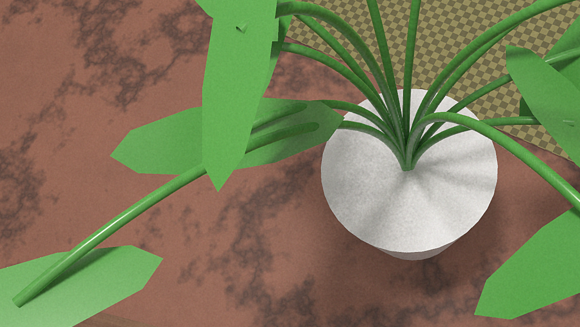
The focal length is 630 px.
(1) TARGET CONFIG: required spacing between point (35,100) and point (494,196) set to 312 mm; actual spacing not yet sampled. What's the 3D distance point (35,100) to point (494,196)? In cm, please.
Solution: 40.6
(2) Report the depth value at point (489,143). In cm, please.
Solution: 37.1
